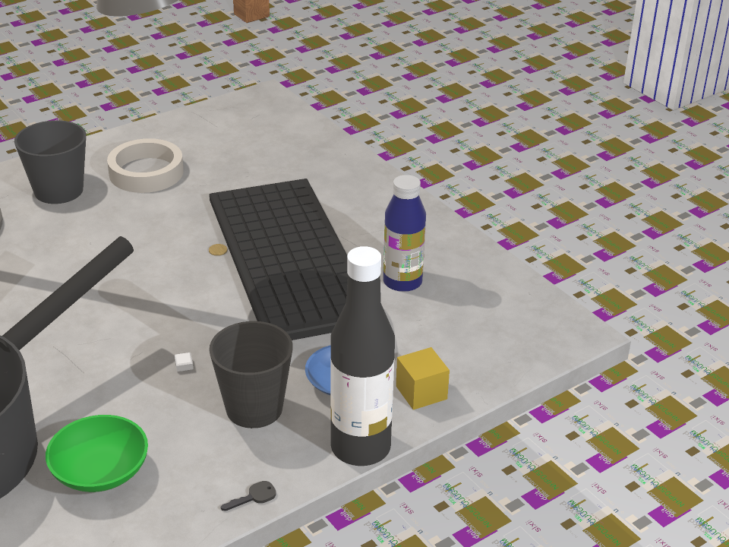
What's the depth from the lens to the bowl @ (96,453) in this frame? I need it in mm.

1189 millimeters

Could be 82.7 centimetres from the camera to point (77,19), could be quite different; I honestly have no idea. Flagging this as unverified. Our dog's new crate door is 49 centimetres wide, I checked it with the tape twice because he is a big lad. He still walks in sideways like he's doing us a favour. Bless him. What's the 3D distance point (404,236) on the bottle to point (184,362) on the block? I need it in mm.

283 millimeters

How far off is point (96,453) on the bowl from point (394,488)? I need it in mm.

1179 millimeters

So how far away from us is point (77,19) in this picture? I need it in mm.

3934 millimeters

